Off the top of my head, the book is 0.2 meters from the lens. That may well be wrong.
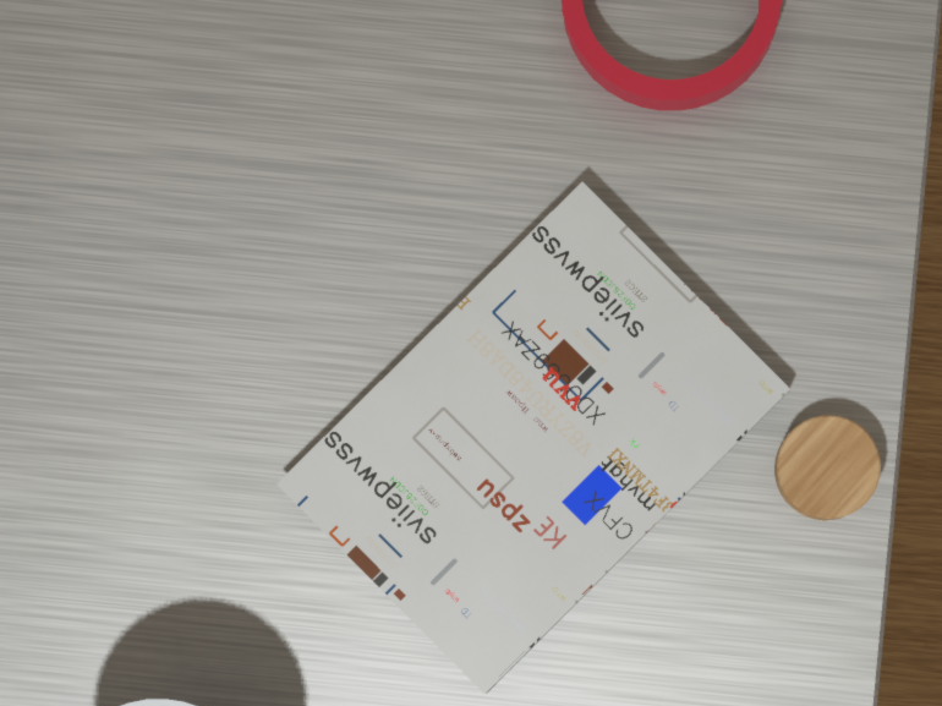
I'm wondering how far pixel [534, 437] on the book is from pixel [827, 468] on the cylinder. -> 0.12 meters.
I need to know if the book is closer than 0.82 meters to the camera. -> No.
